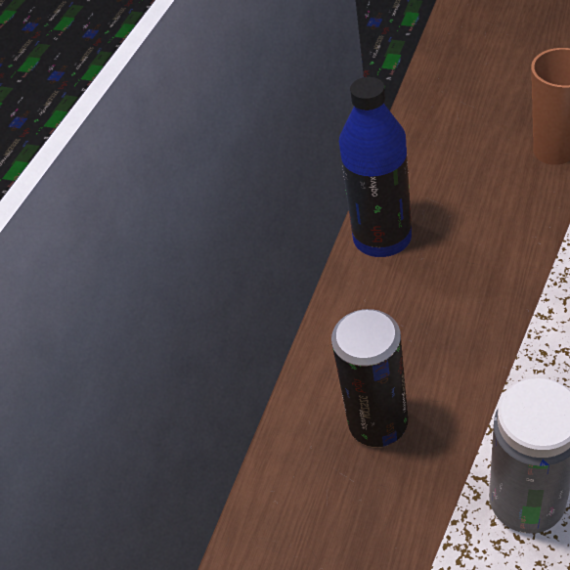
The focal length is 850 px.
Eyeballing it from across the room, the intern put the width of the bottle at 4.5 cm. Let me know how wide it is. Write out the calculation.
Depth ≈ 79.4 cm
Endpoints: (343, 169), (407, 165)
Apparent size = √((407 − 343)² + (169 − 165)²) = 64 px
Physical size = depth × apparent size / focal length = 79.4 × 64 / 850 = 6.0 cm
